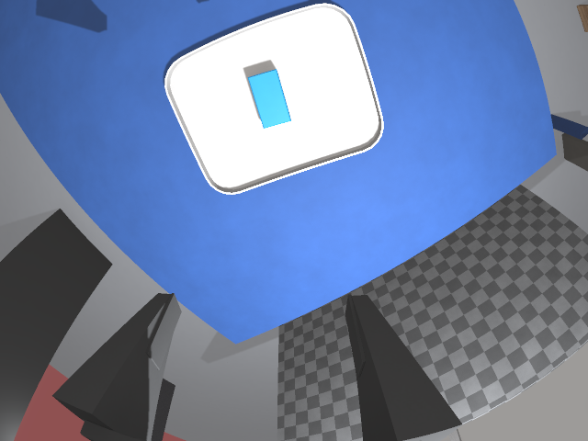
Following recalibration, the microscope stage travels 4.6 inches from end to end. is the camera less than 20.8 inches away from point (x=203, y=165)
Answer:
yes
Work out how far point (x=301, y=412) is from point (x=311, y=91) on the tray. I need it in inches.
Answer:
My estimate is 24.5 inches.
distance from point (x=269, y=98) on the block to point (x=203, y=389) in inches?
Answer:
Roughly 104.9 inches.
